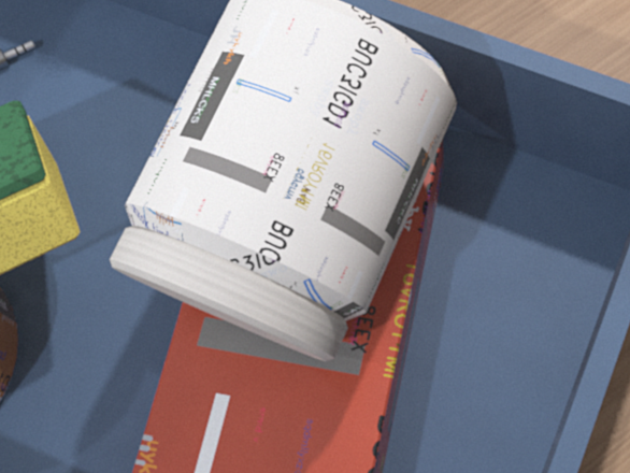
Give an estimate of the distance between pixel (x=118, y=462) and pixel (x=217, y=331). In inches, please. Roughly 2.8 inches.
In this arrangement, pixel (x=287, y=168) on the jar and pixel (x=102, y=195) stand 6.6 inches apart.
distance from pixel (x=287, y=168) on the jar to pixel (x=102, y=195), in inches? 6.6 inches.
